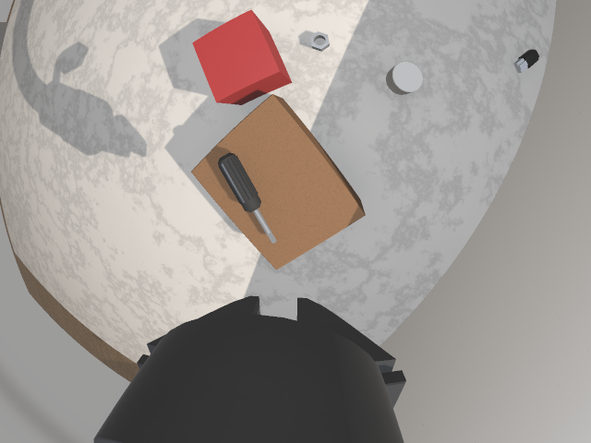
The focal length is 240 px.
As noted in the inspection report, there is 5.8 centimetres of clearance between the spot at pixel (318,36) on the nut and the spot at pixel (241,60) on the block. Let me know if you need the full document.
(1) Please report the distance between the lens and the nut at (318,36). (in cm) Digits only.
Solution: 12.4
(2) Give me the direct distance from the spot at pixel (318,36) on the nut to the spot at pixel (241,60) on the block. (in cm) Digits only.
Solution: 5.8
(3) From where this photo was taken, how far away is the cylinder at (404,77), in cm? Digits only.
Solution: 11.5
